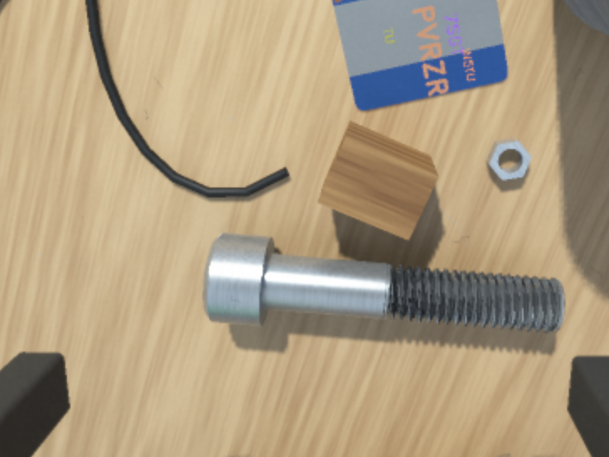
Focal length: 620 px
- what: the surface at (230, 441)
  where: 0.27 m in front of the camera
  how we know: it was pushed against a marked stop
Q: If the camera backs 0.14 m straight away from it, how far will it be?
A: 0.41 m
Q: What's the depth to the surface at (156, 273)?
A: 0.25 m
